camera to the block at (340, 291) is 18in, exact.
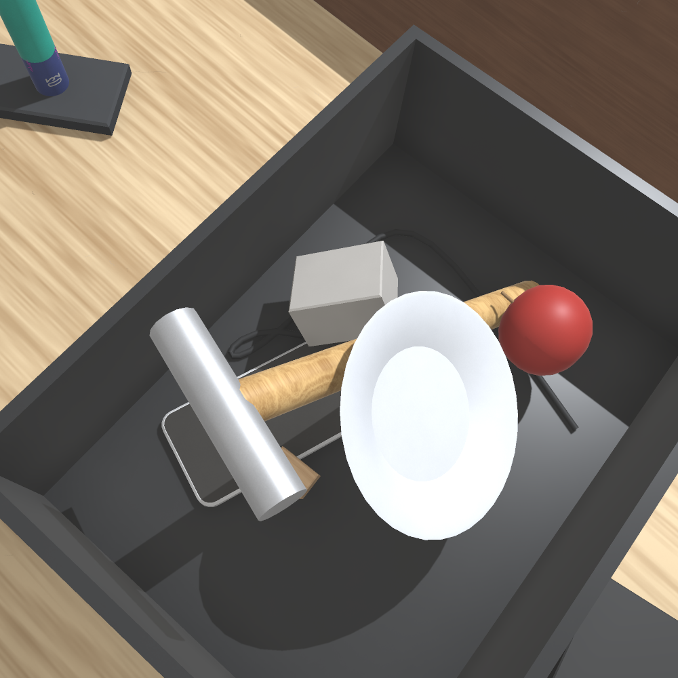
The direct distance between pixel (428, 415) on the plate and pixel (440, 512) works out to 2in.
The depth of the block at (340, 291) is 18in.
